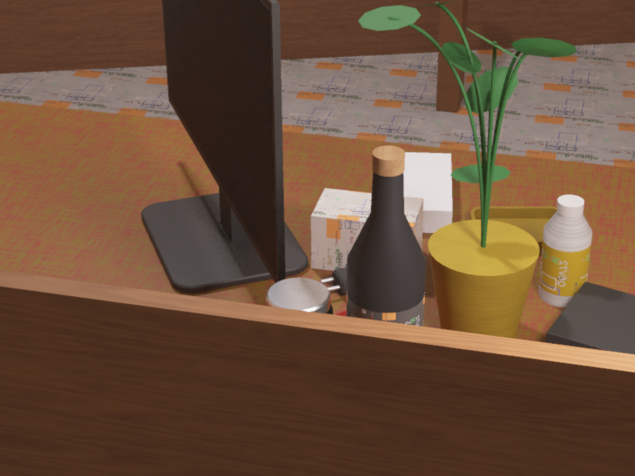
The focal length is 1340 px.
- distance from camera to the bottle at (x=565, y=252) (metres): 1.51
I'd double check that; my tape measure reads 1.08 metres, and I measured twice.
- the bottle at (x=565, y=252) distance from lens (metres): 1.08
